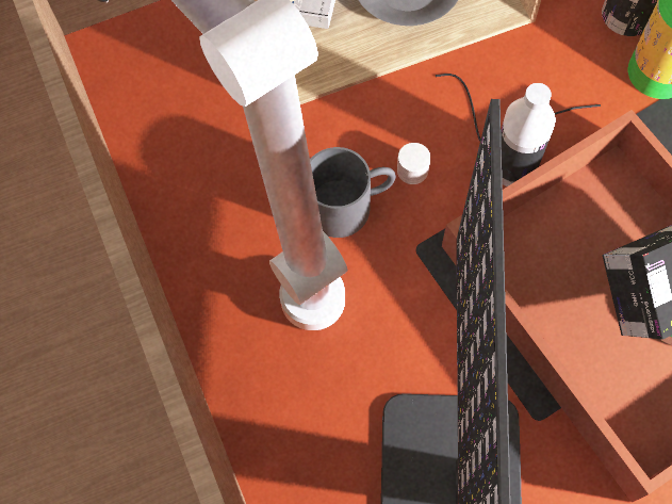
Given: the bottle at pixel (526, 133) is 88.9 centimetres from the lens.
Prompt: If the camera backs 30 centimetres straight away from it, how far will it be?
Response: Going by the figure you gave, it's 118.9 centimetres.

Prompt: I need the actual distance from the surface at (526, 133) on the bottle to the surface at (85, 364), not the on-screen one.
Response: Straight line: 100.9 centimetres.

